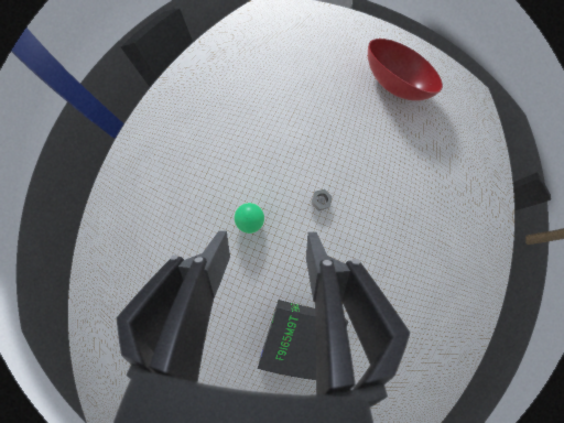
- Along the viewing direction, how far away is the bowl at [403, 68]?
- 12.4 inches.
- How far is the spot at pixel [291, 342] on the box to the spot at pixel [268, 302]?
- 2.6 inches.
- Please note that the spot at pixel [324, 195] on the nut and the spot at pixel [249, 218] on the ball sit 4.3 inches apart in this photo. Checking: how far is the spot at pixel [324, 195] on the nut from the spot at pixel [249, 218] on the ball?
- 4.3 inches.
